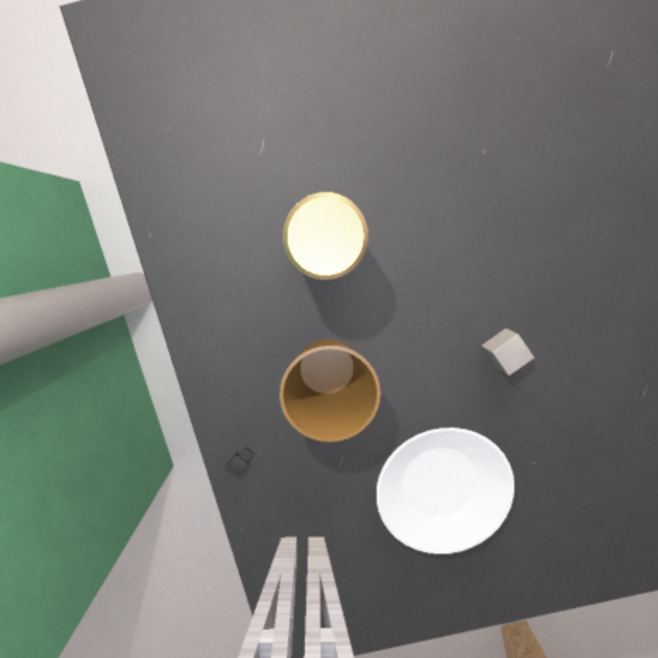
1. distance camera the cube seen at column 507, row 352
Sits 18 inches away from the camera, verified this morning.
The depth is 18 inches.
